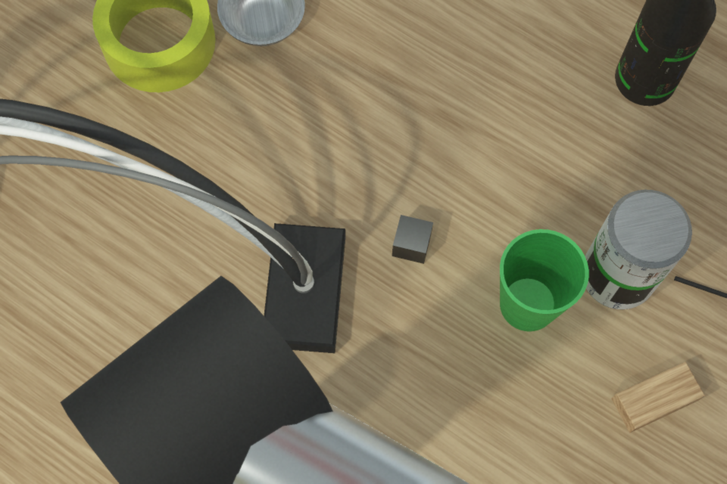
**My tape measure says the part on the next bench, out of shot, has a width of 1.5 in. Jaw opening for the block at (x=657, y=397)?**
1.3 in

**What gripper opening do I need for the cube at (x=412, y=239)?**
1.2 in

